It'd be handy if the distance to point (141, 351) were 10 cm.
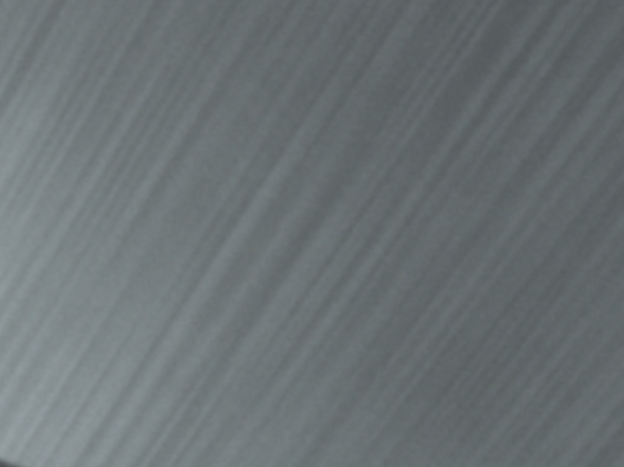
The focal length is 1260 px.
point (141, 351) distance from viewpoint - 18 cm.
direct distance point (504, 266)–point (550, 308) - 1 cm.
